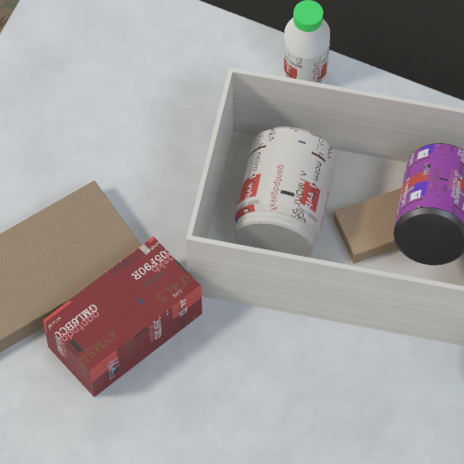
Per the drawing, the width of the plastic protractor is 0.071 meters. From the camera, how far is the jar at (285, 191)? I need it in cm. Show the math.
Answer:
Physical span ≈ 8.7 cm
Endpoints: (244, 180), (328, 199)
Apparent span = √((328 - 244)² + (199 - 180)²) = 86 px
Focal length ≈ 2250 px
Depth = focal length · physical span / apparent span = 2250 · 8.7 / 86 = 227.6 cm
